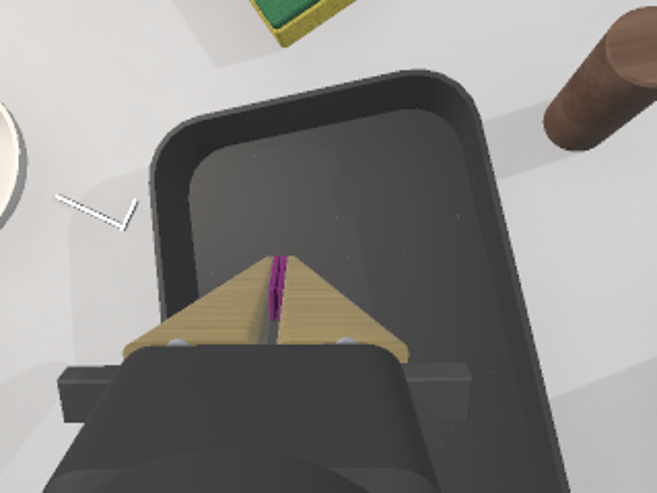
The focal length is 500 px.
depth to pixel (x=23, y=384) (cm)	27
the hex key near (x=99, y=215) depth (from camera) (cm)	27.1
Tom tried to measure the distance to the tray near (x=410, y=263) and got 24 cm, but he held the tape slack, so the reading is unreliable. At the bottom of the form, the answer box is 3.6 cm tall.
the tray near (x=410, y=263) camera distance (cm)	24.7
